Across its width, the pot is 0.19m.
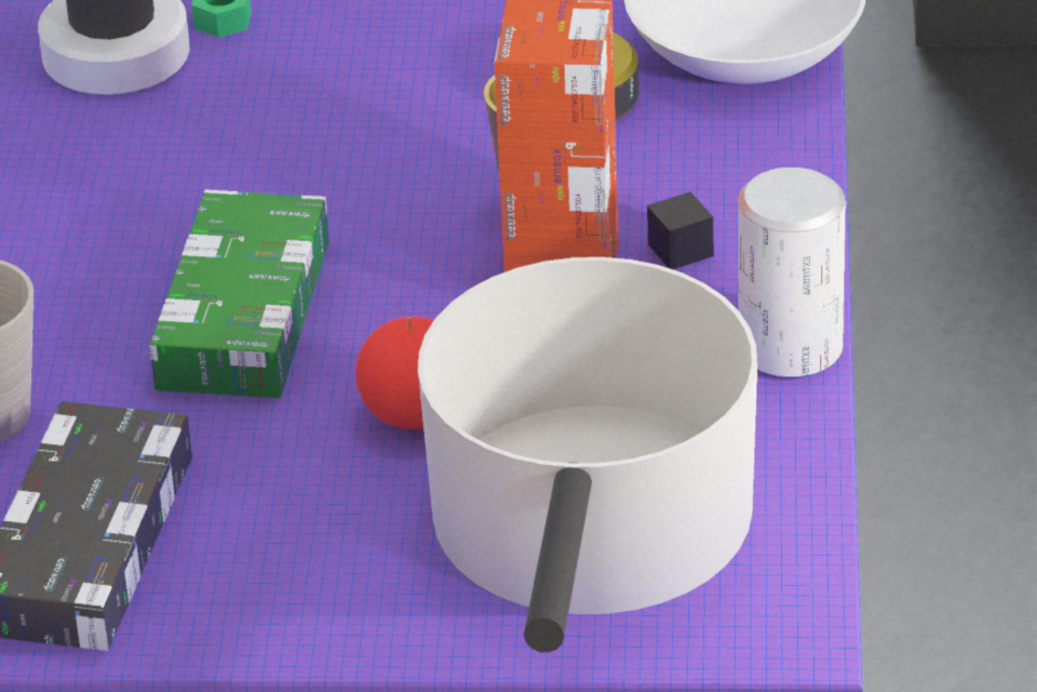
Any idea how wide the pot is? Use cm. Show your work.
True span = 19.0 cm, as given
No estimate is needed, so the answer is 19.0 cm.
